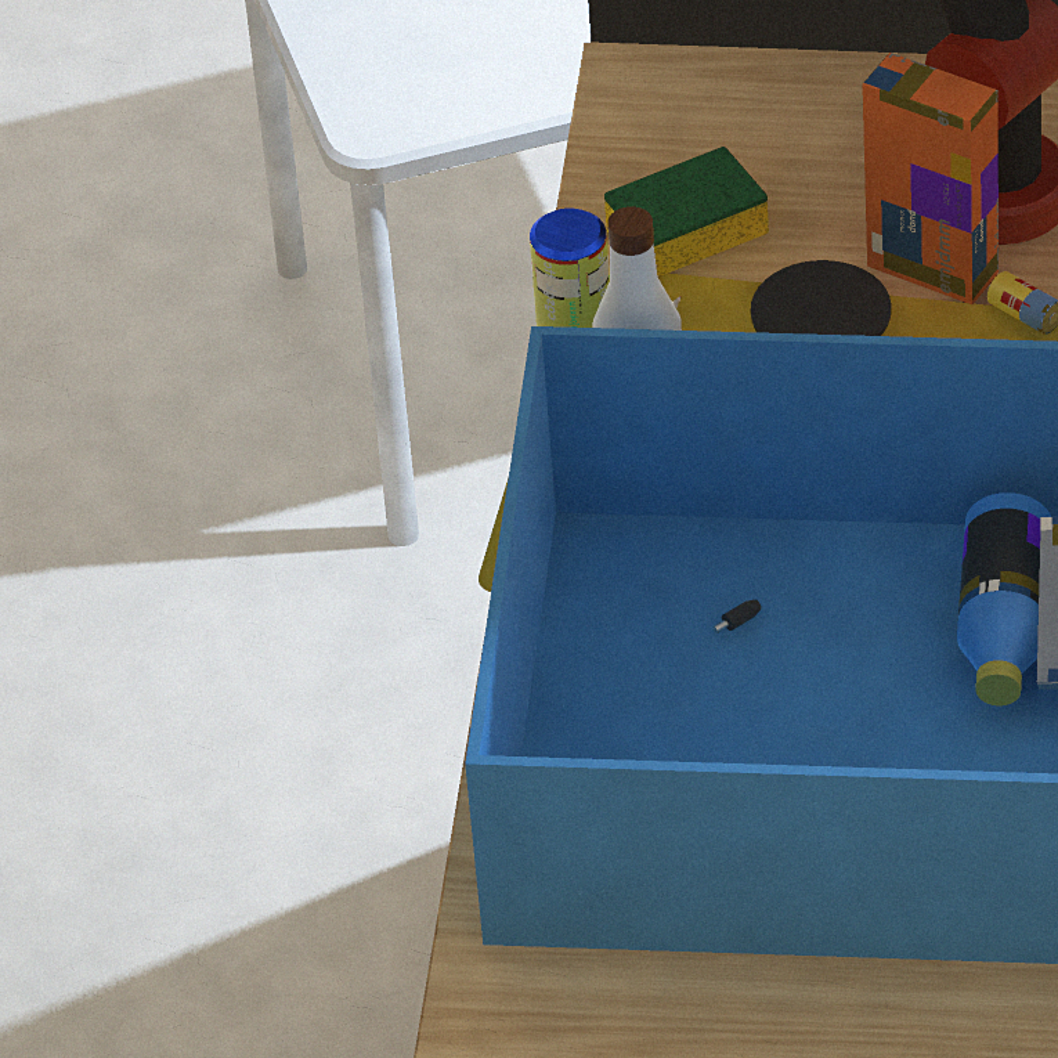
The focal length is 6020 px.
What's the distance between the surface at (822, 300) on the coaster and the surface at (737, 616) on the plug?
0.33 m

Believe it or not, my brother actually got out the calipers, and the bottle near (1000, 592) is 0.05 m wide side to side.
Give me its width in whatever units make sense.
0.05 m

